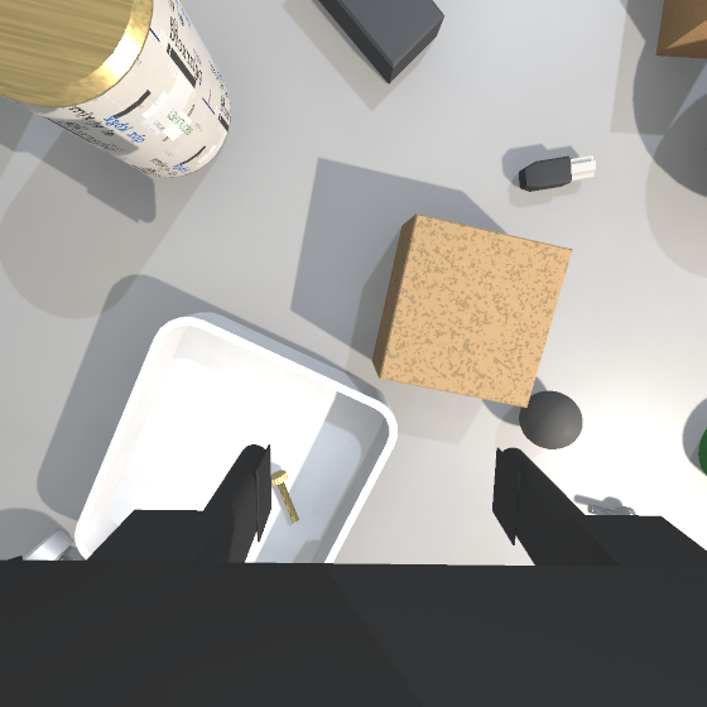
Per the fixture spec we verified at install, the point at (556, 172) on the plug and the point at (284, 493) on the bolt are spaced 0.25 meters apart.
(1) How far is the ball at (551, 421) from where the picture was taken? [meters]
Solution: Roughly 0.244 meters.
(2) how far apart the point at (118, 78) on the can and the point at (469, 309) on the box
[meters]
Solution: Roughly 0.17 meters.
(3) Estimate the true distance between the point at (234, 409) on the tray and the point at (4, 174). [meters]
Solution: Roughly 0.187 meters.
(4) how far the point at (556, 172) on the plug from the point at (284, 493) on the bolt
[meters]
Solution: 0.25 meters.
